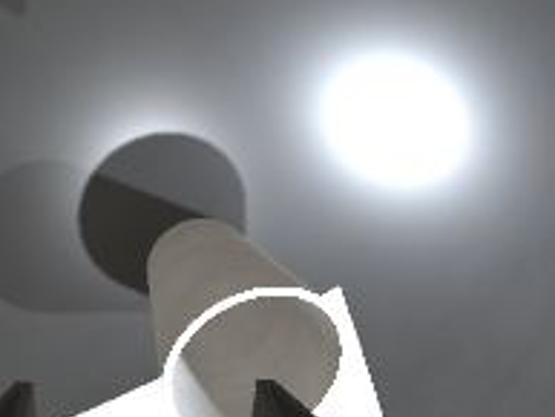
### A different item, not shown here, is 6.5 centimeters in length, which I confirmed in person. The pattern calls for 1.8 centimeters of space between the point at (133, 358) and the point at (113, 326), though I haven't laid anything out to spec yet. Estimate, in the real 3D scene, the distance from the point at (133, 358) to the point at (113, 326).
2.3 centimeters

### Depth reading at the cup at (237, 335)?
30.2 centimeters

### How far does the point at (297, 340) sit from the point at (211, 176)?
8.8 centimeters

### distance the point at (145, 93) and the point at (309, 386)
14.6 centimeters

